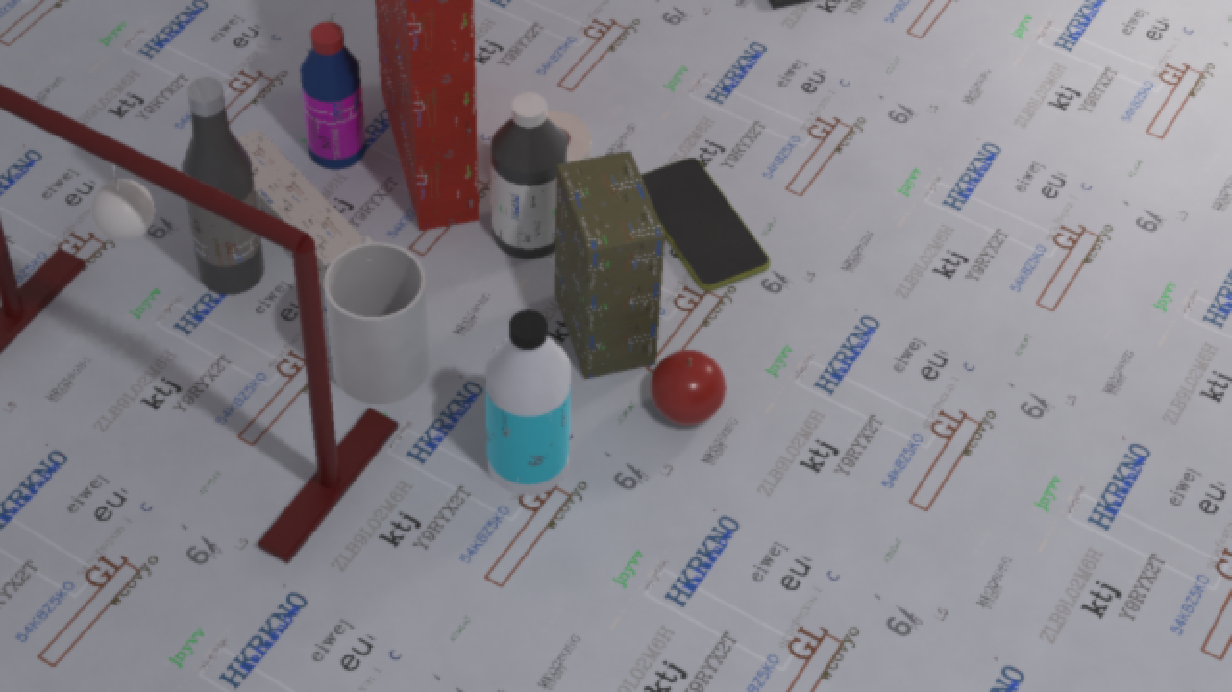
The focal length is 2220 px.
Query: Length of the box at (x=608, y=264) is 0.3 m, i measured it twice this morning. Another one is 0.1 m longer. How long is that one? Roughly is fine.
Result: 0.4 m
